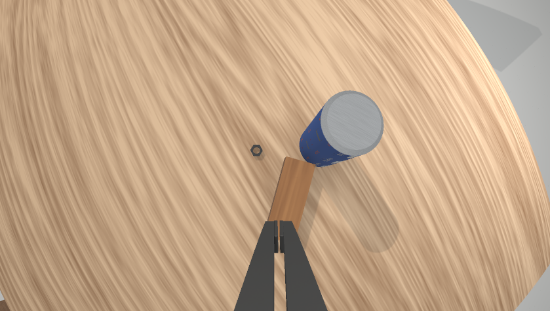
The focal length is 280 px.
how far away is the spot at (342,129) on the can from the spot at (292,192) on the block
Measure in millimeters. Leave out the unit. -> 121
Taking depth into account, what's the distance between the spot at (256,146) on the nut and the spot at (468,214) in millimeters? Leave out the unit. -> 326
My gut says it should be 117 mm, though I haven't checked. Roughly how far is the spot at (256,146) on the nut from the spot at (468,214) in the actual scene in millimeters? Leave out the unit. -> 326
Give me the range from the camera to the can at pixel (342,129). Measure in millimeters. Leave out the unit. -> 208
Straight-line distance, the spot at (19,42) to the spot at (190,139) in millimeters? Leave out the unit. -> 425
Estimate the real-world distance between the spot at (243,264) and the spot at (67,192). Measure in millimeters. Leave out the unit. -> 269
